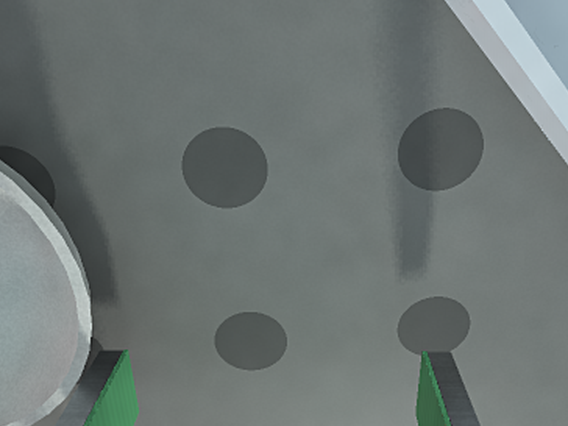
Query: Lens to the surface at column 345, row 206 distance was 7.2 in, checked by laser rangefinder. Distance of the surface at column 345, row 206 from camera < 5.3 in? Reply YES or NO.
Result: NO.
